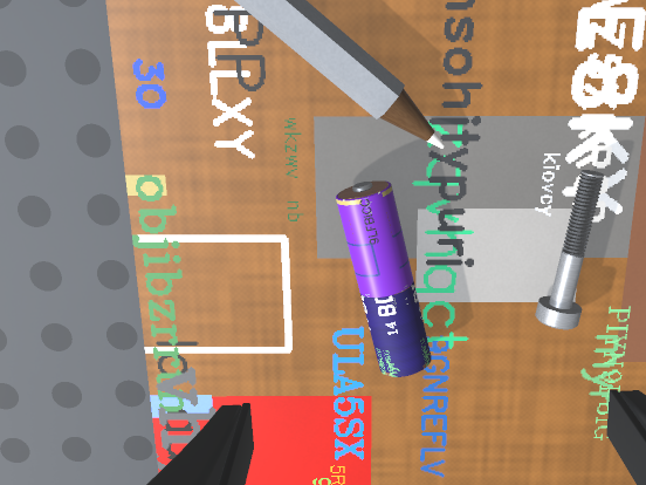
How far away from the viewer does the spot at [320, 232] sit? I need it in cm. 19.9
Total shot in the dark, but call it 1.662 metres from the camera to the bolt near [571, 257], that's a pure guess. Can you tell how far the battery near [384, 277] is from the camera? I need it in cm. 18.7
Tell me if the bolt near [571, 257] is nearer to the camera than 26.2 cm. Yes.
